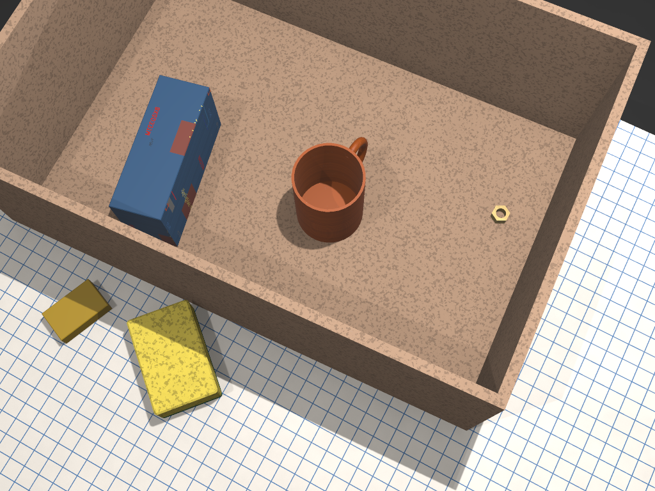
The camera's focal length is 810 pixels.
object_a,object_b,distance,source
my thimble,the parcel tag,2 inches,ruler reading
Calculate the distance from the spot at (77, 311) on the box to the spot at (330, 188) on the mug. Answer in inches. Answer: ~13.1 inches
